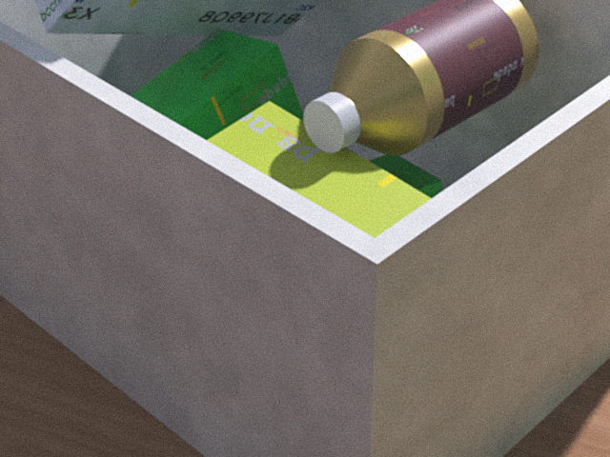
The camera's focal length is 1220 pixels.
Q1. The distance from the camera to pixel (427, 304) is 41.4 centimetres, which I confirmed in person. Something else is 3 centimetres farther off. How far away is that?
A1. 44.4 centimetres.

